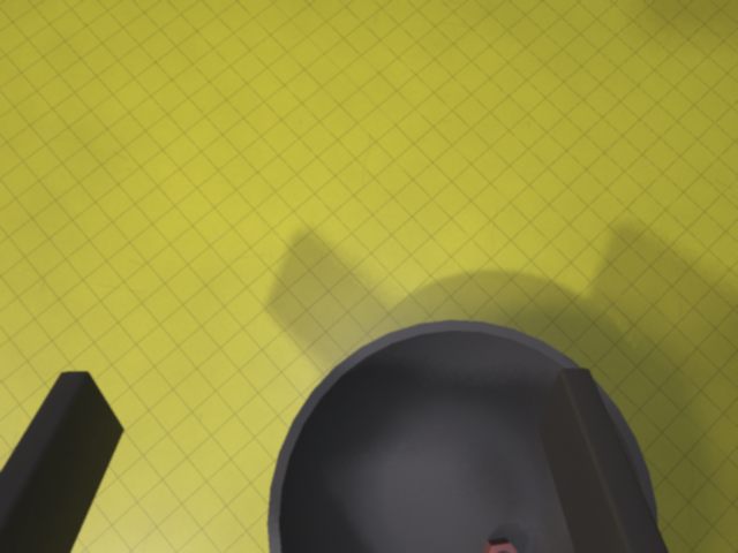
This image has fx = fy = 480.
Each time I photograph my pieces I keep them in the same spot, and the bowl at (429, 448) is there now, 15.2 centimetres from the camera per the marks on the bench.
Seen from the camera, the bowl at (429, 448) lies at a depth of 15.2 centimetres.
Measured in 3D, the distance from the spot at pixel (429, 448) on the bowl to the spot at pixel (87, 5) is 20.6 centimetres.
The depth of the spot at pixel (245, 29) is 18.4 centimetres.
